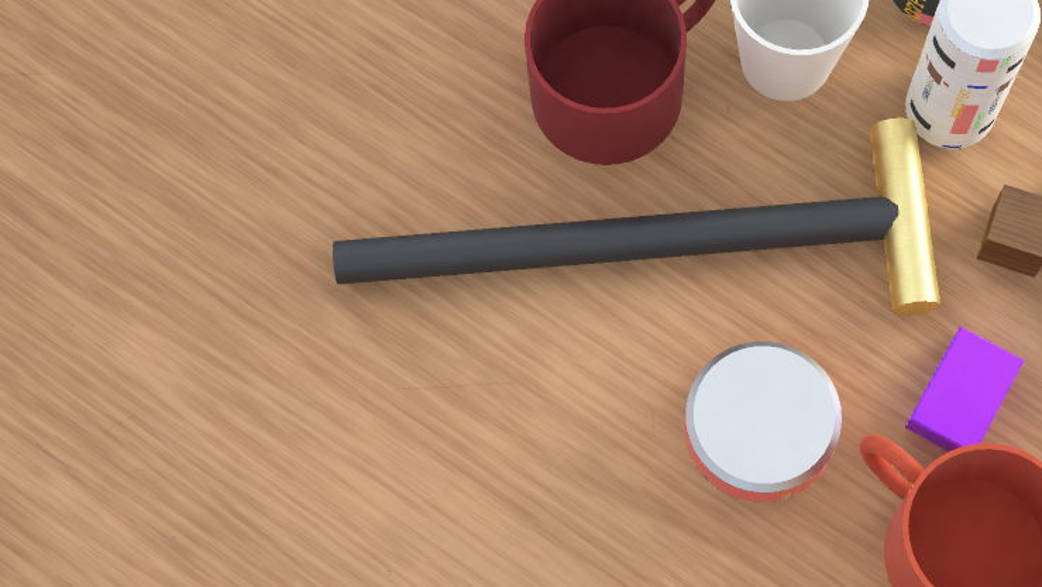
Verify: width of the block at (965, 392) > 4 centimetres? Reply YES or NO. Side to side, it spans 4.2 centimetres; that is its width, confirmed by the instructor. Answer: YES
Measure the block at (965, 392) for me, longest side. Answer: 7 centimetres
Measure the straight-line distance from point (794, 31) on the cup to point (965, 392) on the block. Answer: 26 centimetres
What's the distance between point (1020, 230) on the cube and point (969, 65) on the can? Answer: 12 centimetres
